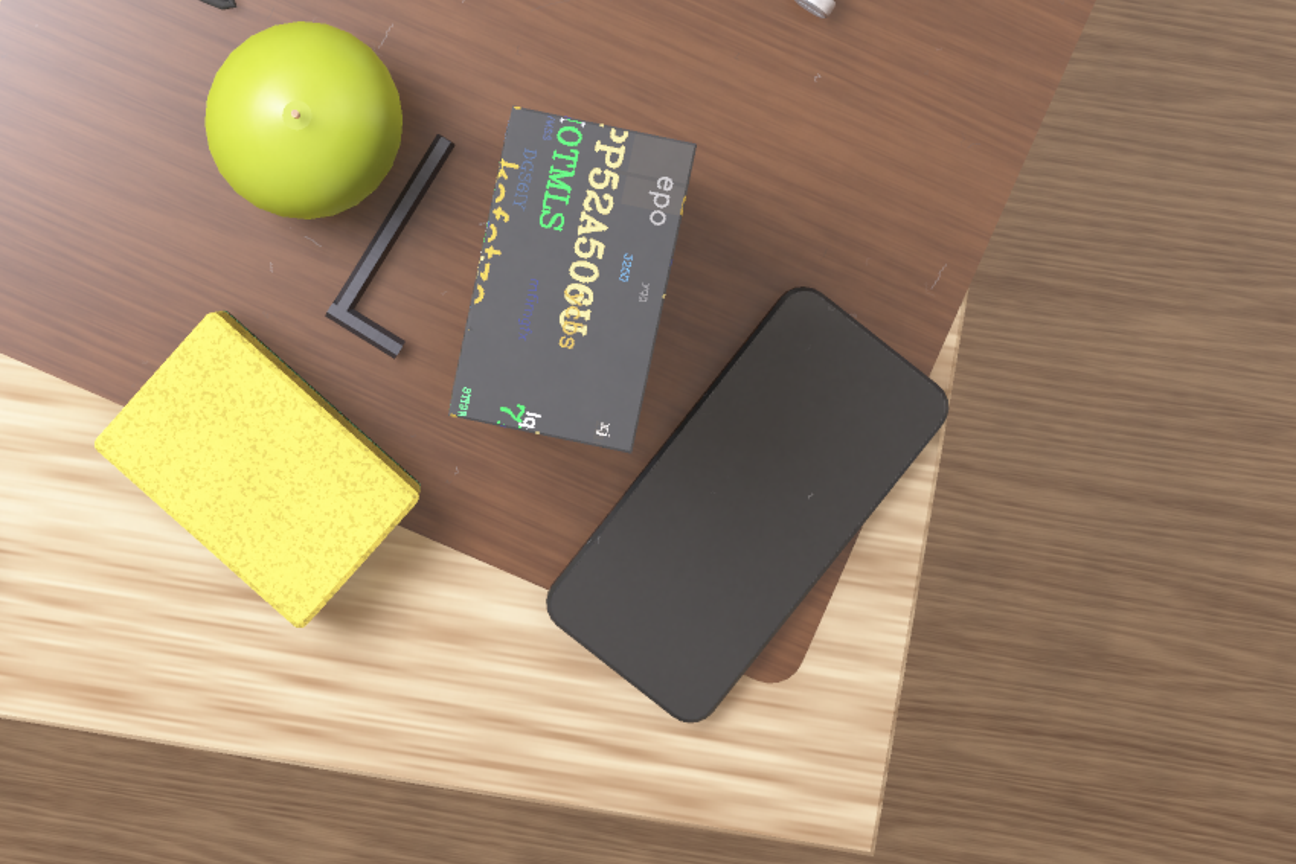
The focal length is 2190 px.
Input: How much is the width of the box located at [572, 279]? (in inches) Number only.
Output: 2.3
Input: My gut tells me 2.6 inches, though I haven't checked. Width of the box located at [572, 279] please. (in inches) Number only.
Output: 2.3
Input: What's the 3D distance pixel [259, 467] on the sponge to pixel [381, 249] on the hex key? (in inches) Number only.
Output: 3.7
